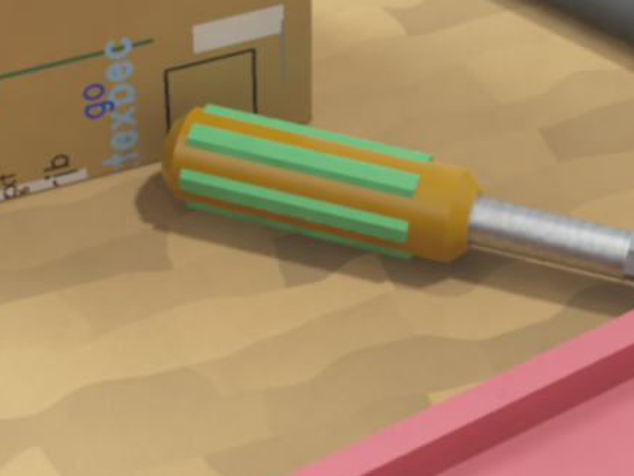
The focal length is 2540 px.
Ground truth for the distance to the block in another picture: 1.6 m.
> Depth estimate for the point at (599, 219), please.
0.472 m.
